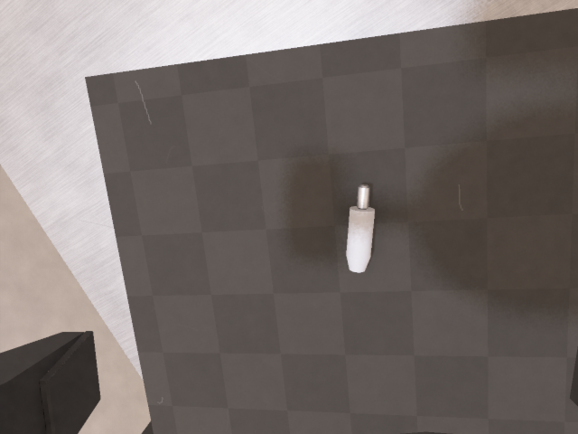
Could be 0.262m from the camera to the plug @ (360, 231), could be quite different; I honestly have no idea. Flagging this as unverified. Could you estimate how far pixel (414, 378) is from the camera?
Roughly 0.226m from the viewpoint.
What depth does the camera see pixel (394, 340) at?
About 0.223m from the camera.
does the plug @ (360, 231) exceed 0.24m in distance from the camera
no
